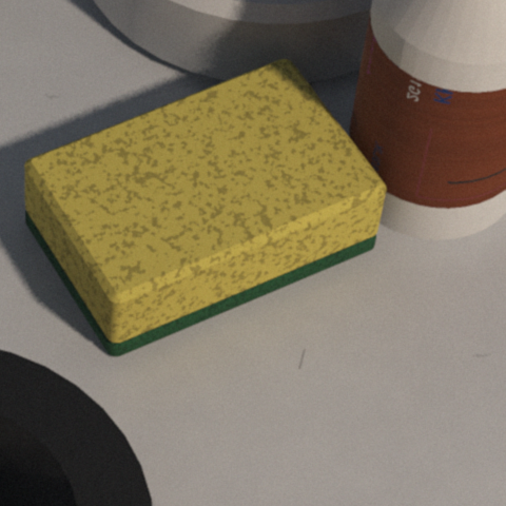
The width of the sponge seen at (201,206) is 62mm.
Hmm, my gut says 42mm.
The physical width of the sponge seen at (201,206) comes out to 62mm.
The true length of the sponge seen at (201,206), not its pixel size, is 93mm.
